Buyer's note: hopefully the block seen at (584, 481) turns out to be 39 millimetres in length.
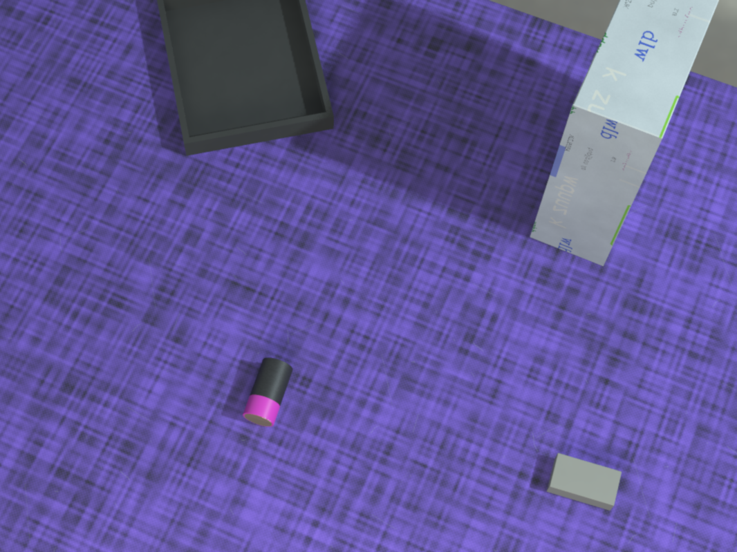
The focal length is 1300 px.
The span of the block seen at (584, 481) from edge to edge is 32 millimetres.
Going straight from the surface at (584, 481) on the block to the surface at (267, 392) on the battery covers 257 millimetres.
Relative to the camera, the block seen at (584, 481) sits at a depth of 1010 millimetres.
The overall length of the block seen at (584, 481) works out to 51 millimetres.
